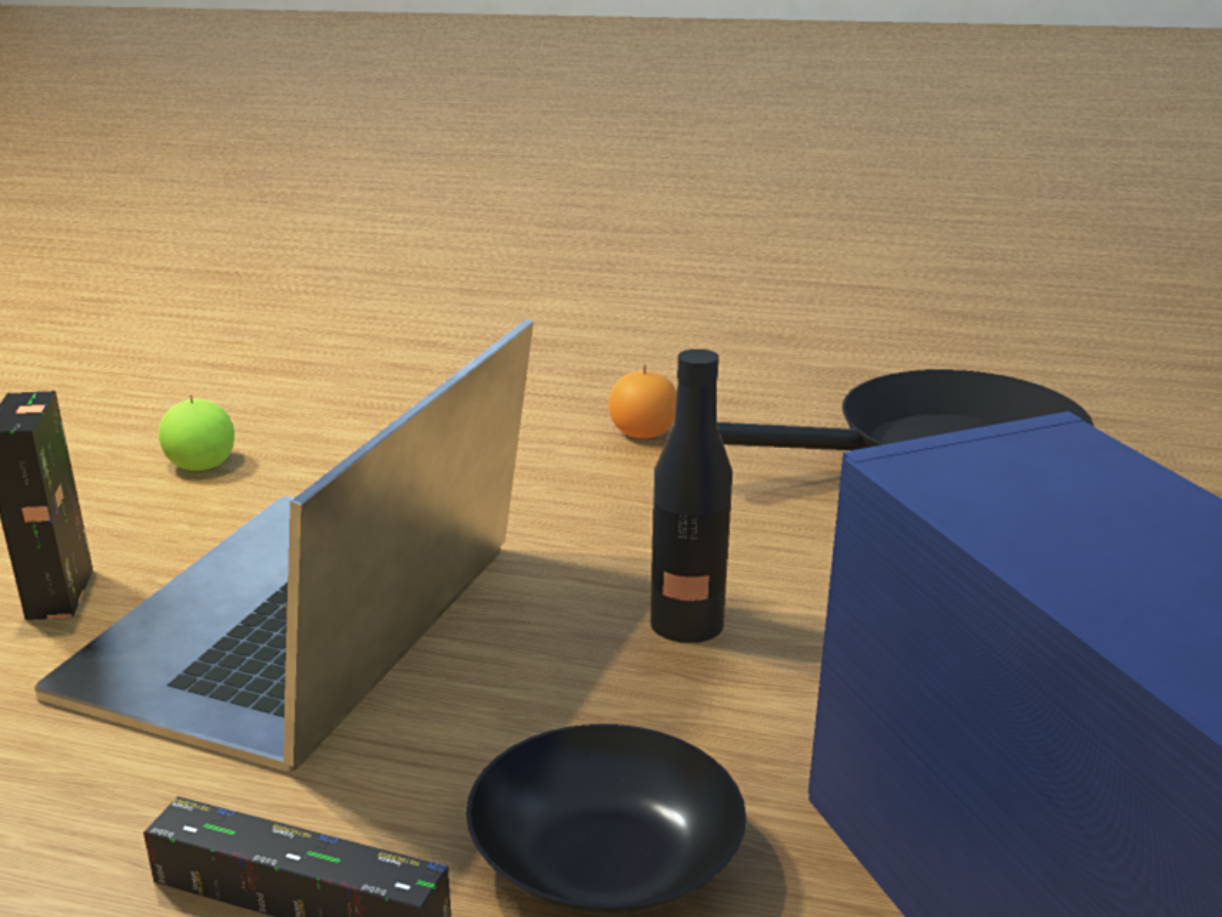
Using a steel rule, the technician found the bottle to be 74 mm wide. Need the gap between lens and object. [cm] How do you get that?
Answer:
Physical size ≈ 7.4 cm (your figure)
Opposite edges: (654, 494), (730, 498)
Size in pixels = √((730 - 654)² + (498 - 494)²) = 76 px
Focal length ≈ 1350 px
Depth = focal length × physical size / size in pixels = 1350 × 7.4 / 76 = 131.4 cm
